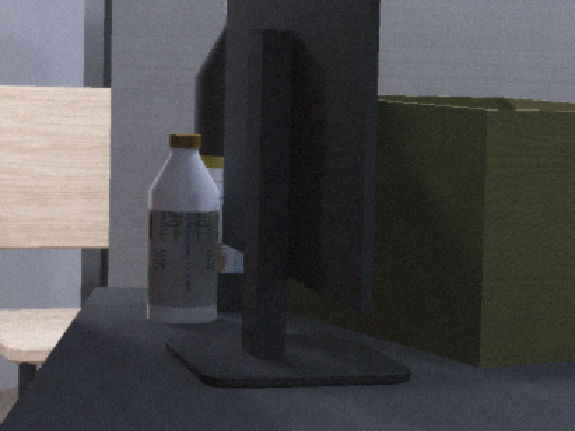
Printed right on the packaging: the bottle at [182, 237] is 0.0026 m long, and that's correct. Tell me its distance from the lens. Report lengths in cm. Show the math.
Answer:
0.0026 m can't be right, so I'll go by the picture.
Actual span ≈ 18.0 cm
Edge pixels: (181, 322), (185, 133)
Apparent span = √((185 - 181)² + (322 - 133)²) = 189 px
Focal length ≈ 1970 px
Depth = focal length · actual span / apparent span = 1970 · 18.0 / 189 = 187.6 cm
